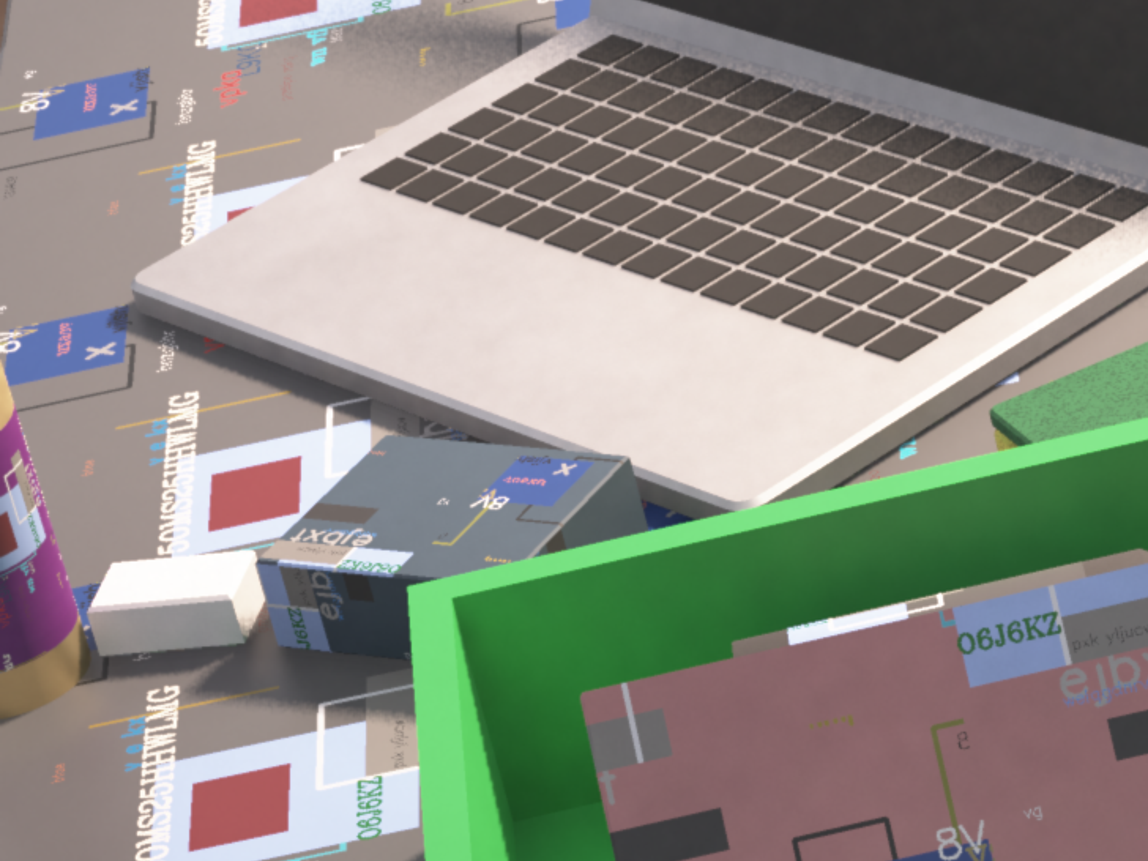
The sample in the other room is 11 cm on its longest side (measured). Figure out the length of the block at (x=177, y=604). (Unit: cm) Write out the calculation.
Depth ≈ 189.2 cm
Edges: (87, 612), (263, 596)
Size in pixels = √((263 - 87)² + (612 - 596)²) = 177 px
Focal length ≈ 6500 px
True size = depth · size in pixels / focal length = 189.2 · 177 / 6500 = 5.2 cm
